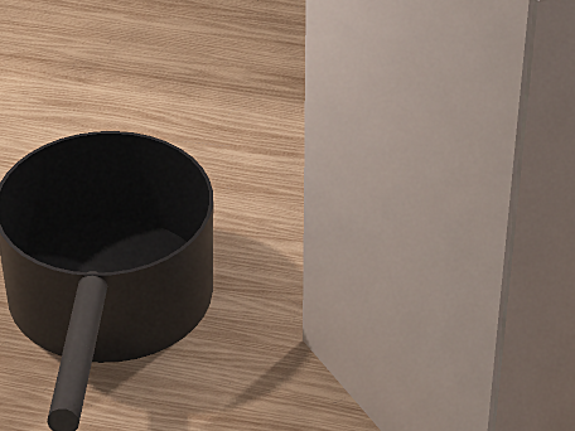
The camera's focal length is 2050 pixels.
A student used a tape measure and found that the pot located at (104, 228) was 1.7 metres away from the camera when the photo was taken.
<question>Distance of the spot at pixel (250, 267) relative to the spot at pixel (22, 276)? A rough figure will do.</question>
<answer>0.2 metres</answer>
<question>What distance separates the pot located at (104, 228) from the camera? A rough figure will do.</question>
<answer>1.7 metres</answer>
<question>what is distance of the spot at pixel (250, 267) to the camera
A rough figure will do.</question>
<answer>1.7 metres</answer>
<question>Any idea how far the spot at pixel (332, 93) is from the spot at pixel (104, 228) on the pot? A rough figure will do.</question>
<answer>0.4 metres</answer>
